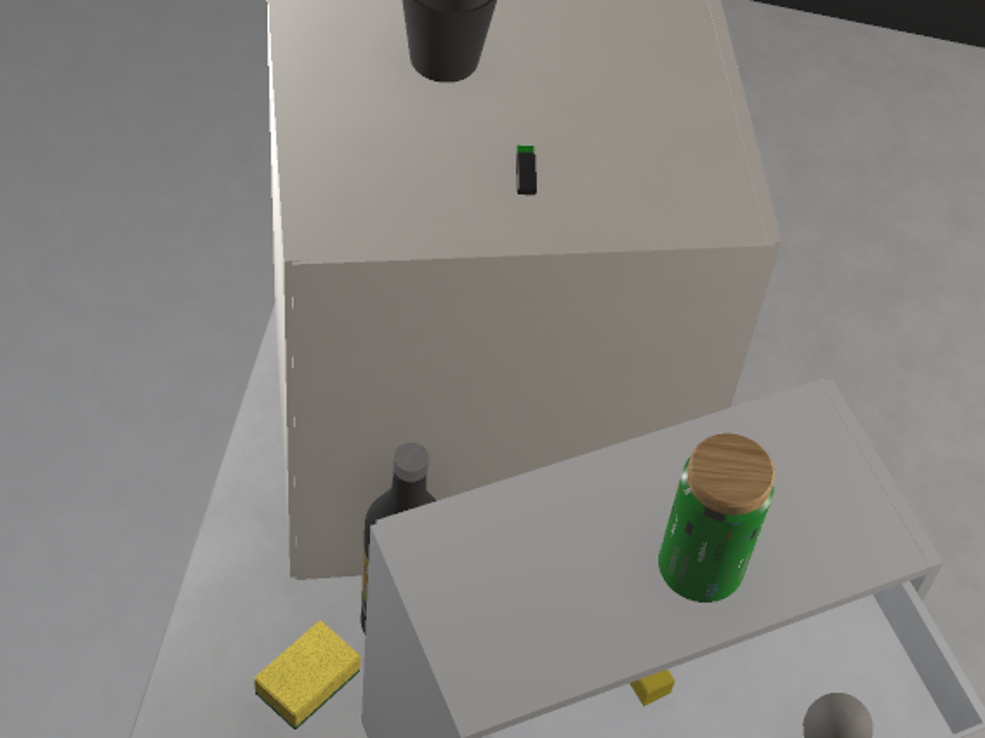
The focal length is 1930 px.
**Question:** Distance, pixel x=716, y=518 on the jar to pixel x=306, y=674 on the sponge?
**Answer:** I get 0.57 metres.

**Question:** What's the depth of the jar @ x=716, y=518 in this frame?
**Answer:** Around 1.45 metres.

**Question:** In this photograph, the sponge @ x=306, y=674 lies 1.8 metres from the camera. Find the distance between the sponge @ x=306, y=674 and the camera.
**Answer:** It's 1.8 metres.

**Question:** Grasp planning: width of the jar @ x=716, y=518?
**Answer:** 0.07 metres

